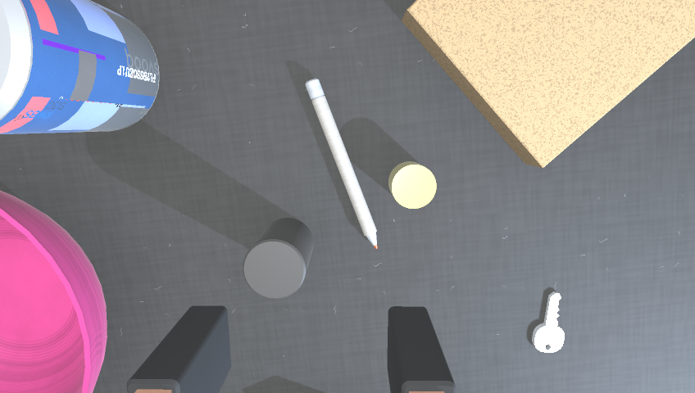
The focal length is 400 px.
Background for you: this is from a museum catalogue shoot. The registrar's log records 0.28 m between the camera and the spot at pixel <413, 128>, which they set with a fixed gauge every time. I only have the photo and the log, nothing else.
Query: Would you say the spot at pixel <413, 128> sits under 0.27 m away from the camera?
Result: Nope.
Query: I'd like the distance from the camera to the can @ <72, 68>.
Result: 0.187 m.
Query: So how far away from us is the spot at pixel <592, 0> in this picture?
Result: 0.238 m.
